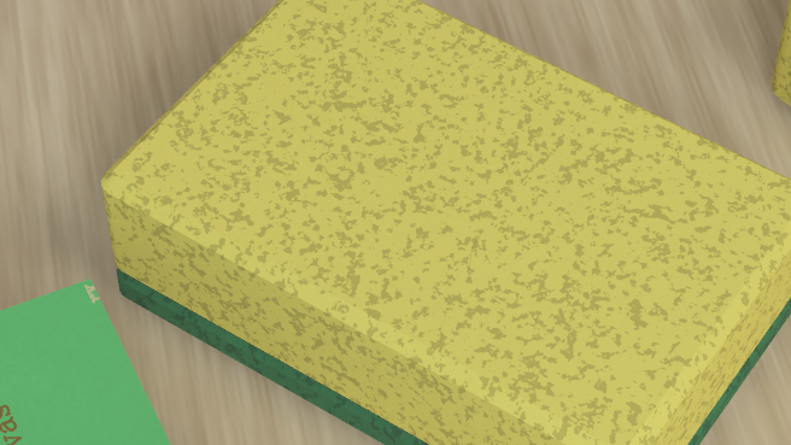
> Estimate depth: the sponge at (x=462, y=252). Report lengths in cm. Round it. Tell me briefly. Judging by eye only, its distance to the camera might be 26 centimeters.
Looks like 30 centimeters.
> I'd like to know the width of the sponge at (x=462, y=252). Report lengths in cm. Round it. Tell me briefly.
roughly 6 centimeters
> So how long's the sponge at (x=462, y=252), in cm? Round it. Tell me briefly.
About 10 centimeters.
